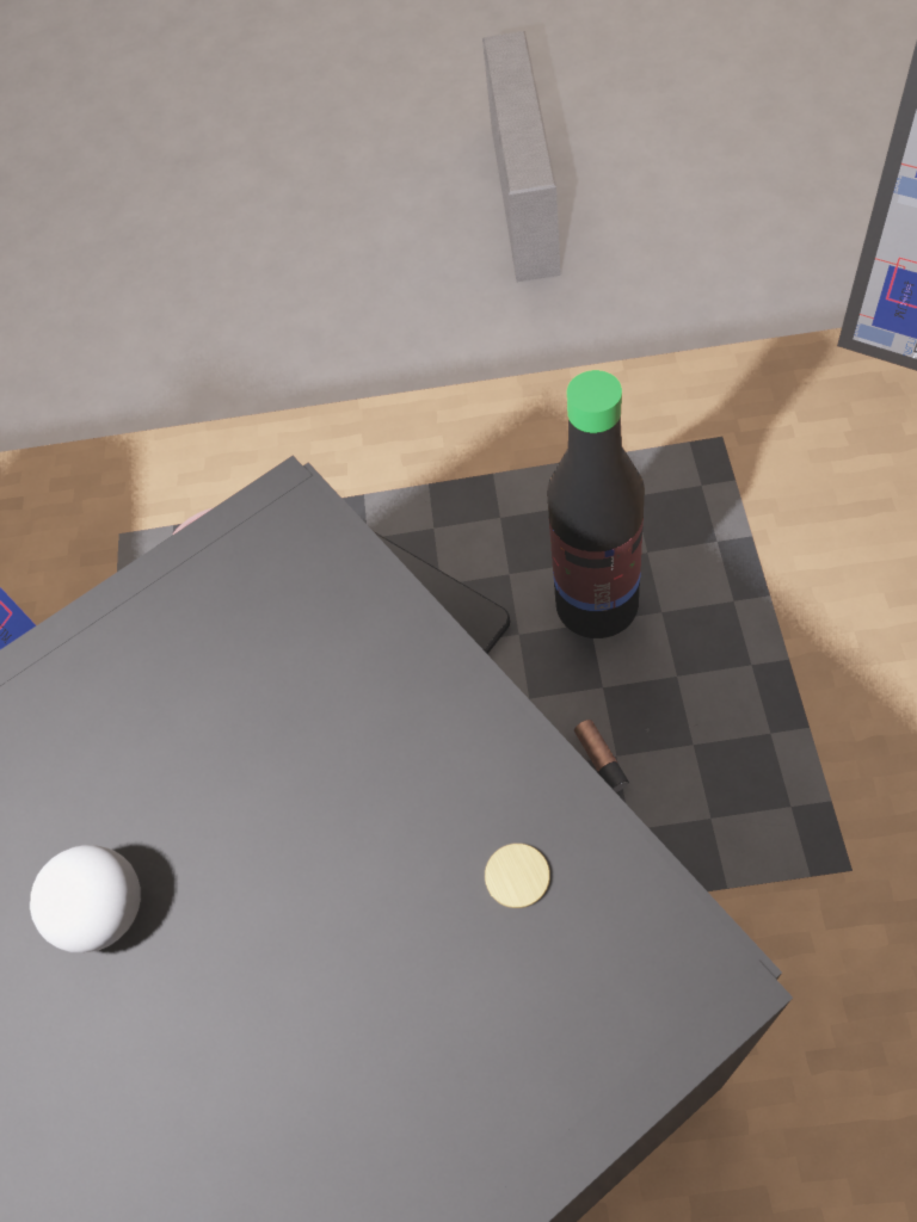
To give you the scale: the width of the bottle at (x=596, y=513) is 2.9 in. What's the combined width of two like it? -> 5.8 in
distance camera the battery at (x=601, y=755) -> About 36.8 in
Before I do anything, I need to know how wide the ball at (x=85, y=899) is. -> About 2 in
